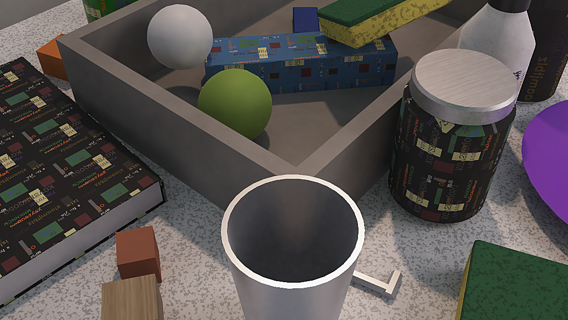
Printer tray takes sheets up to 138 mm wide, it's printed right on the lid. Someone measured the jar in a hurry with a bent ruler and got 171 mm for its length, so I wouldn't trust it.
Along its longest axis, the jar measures 126 mm.
